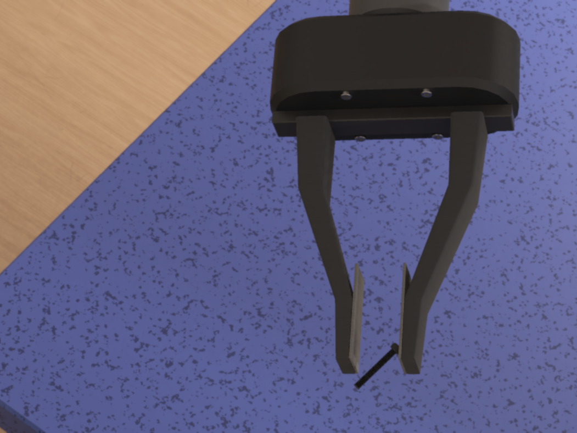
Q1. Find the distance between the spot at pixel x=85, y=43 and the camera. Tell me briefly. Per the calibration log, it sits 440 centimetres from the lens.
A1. Along the camera's viewing axis, the spot at pixel x=85, y=43 is 440 centimetres out.

